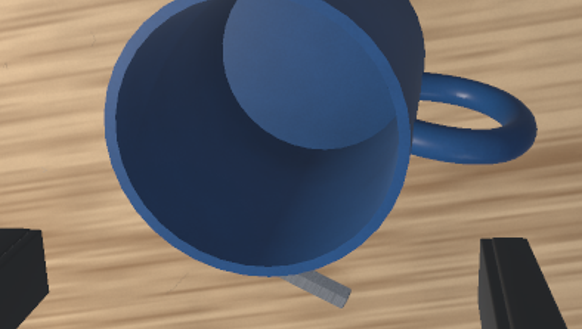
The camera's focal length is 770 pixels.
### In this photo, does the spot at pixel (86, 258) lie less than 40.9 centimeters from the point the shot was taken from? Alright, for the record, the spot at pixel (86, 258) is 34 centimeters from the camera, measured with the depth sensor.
yes

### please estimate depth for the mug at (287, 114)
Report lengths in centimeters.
29.5

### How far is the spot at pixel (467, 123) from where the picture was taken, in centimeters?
28.6

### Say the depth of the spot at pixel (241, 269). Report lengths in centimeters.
21.3

